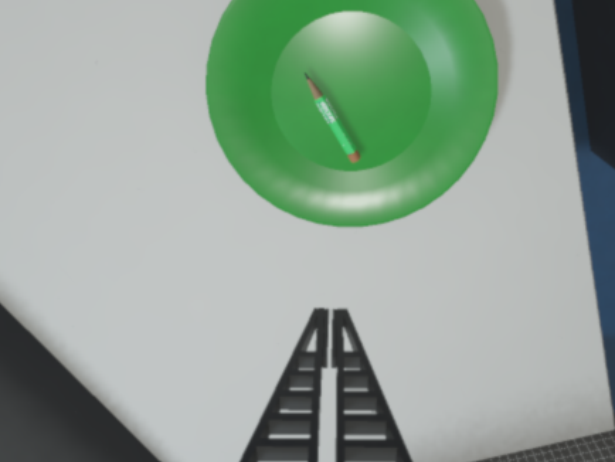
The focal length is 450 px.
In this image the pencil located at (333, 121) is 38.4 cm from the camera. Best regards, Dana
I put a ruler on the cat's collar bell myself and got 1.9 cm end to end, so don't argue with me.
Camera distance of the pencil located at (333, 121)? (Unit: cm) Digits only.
38.4
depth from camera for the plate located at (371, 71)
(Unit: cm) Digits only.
36.8
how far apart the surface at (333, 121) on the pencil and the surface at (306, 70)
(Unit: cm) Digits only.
4.8
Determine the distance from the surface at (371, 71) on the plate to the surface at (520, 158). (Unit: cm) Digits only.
16.5
